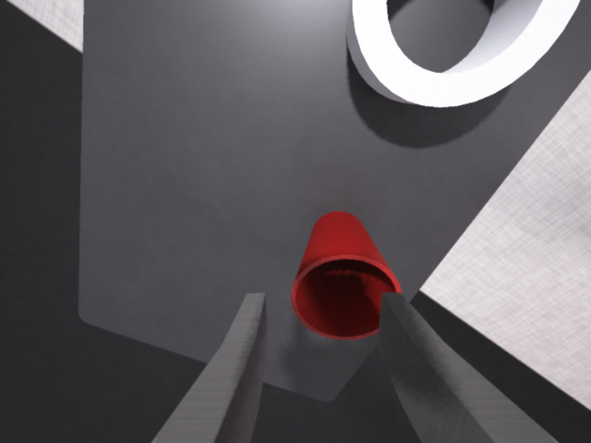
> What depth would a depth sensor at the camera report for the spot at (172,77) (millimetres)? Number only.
205
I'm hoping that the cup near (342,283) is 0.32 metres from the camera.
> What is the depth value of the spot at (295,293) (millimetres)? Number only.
174
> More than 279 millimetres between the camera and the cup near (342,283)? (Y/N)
N
